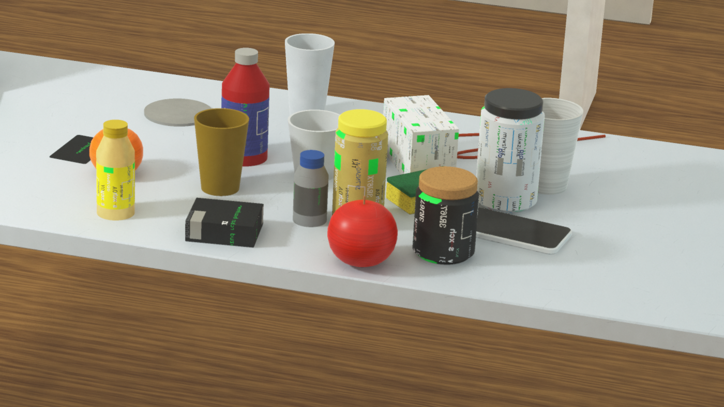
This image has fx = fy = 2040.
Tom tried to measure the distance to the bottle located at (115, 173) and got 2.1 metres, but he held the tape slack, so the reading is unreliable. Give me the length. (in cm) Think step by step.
Depth ~ 251.2 cm
Opposite edges: (115, 119), (115, 220)
Span in the image = 220 - 119 = 101 px
Physical span = depth * span in the image / focal length = 251.2 * 101 / 2040 = 12.4 cm
